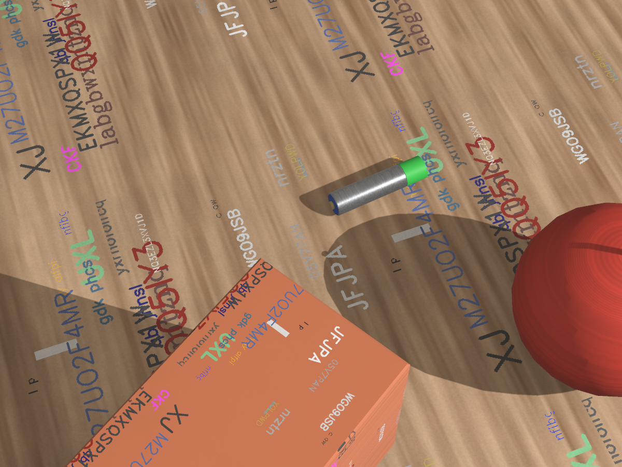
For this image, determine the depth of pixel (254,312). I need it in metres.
0.346 m

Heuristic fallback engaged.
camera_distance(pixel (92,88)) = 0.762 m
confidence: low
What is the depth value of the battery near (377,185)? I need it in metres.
0.452 m

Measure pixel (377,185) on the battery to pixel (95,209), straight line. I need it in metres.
0.123 m

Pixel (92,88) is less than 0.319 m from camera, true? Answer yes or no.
No

